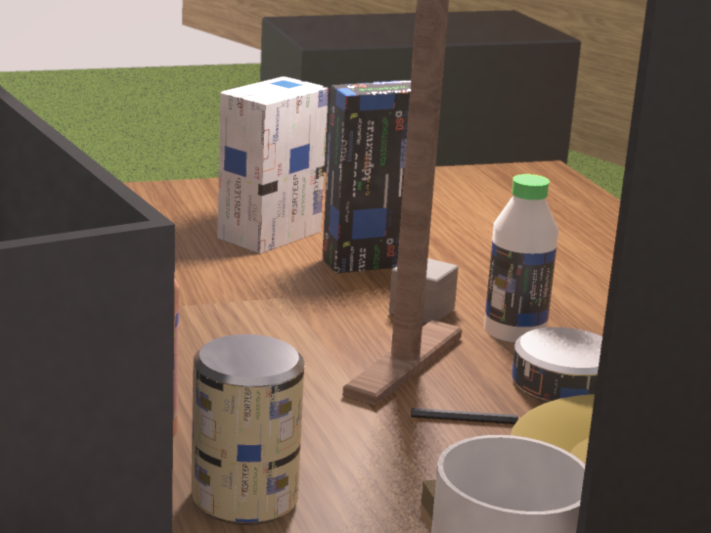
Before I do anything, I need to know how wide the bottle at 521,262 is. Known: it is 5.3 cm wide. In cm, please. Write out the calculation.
Real span ≈ 5.3 cm (from the question)
Answer: 5.3 cm
